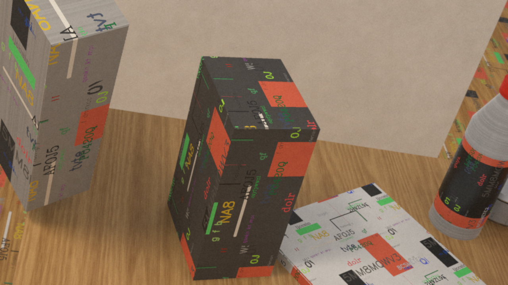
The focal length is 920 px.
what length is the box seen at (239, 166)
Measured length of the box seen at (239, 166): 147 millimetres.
147 millimetres

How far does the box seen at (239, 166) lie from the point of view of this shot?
about 545 millimetres

